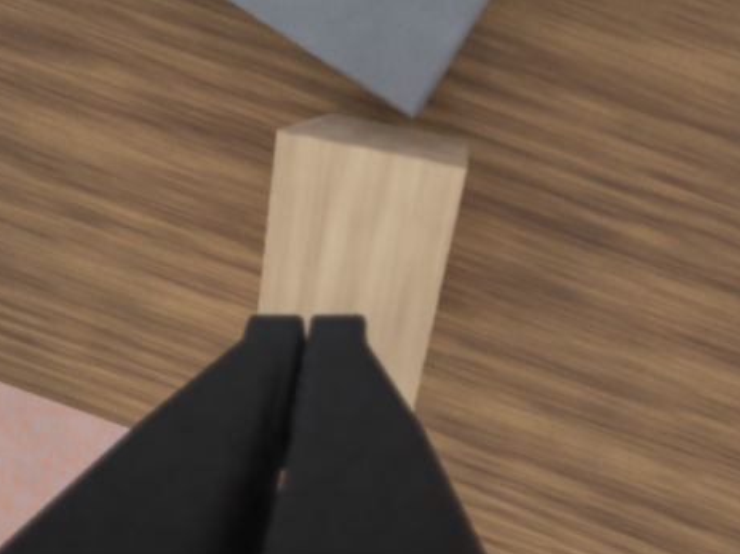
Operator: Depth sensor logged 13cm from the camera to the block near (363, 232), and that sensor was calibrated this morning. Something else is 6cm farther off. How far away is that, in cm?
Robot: 19cm
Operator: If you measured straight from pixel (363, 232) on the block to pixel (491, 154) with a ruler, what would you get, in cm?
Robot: 6cm
